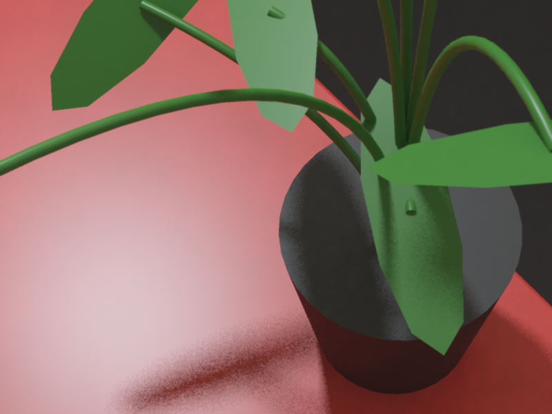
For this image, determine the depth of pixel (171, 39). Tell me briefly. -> Approximately 0.871 m.
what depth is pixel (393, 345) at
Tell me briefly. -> Roughly 0.71 m.
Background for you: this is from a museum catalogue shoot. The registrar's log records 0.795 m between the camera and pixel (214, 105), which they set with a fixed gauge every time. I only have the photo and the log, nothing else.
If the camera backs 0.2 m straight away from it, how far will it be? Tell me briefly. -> Going by the figure you gave, it's 0.995 m.
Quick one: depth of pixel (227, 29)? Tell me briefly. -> 0.814 m.
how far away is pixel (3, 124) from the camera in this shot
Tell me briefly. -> The camera is 0.793 m from pixel (3, 124).
